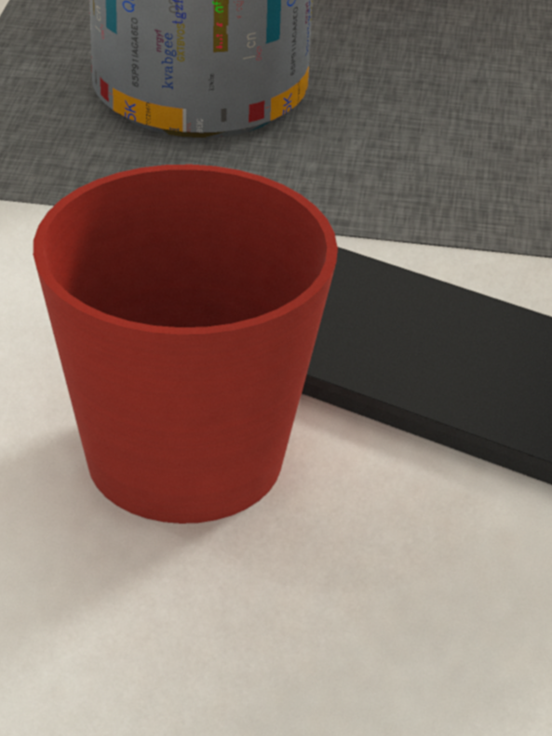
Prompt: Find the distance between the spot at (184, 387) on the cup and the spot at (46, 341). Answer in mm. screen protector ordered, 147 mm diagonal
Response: 124

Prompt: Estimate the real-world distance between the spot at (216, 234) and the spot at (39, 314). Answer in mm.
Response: 92

